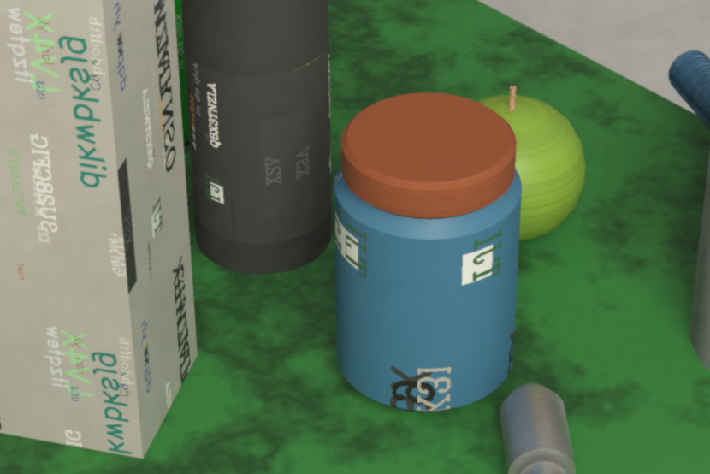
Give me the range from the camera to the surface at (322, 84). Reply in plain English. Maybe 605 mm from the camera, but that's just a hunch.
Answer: Approximately 764 mm.
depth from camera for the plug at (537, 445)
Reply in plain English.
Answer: Somewhere near 681 mm.
